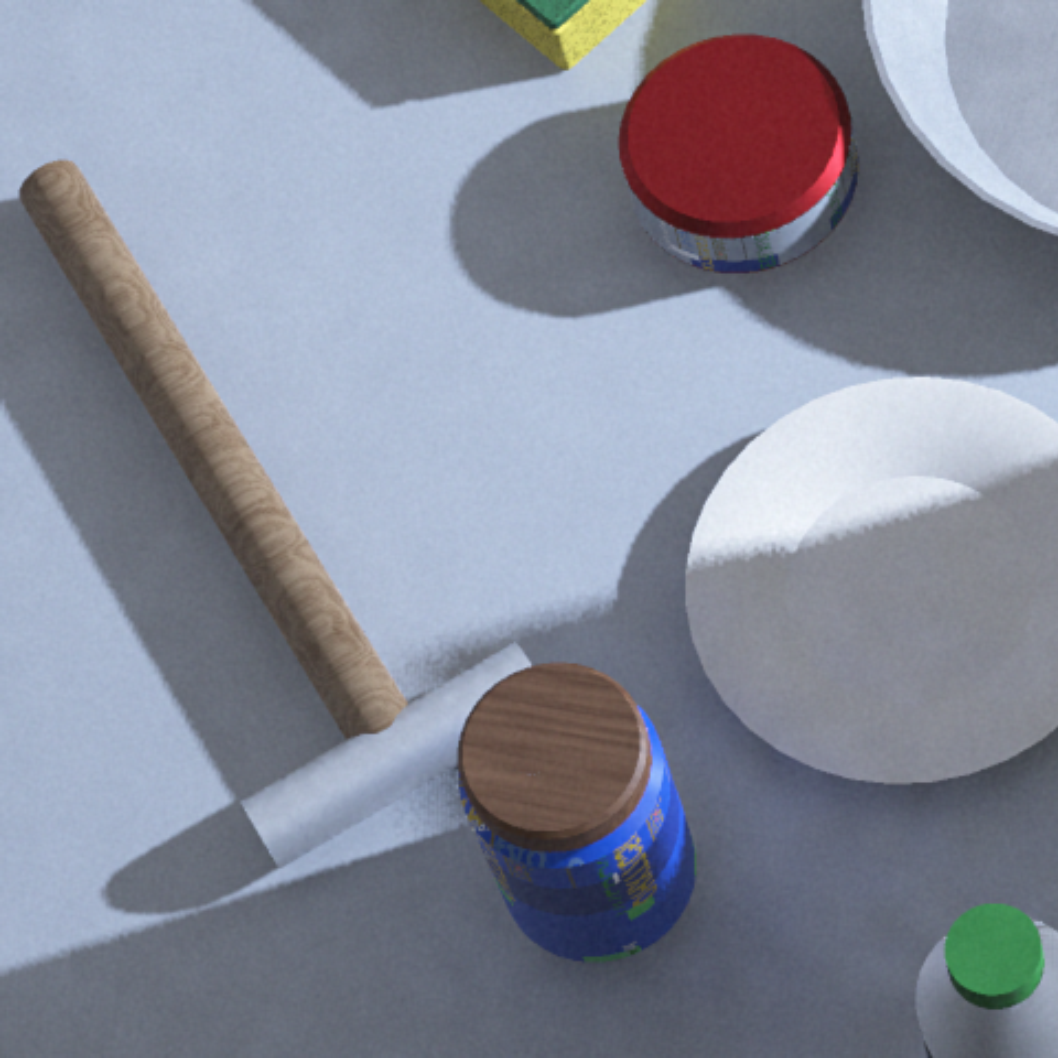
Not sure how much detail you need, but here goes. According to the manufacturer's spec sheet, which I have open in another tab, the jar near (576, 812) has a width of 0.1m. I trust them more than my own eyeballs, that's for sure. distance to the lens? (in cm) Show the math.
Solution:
Real size = 10.0 cm (as stated)
Edge pixels: (483, 849), (669, 775)
Size in pixels = sqrt((669 - 483)**2 + (849 - 775)**2) = 200 px
Focal length ~ 4780 px
Depth = focal length * real size / size in pixels = 4780 * 10.0 / 200 = 239.0 cm
